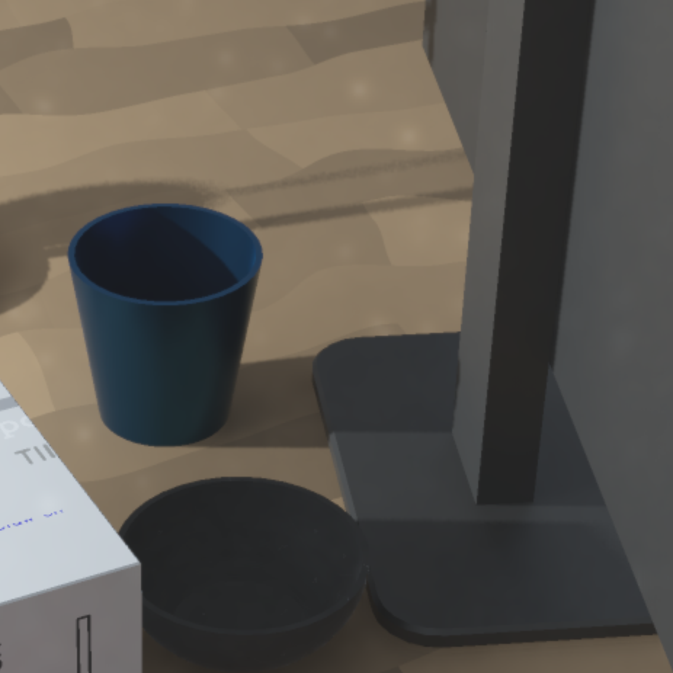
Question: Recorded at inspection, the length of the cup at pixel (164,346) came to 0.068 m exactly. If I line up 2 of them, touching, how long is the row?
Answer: 0.136 m

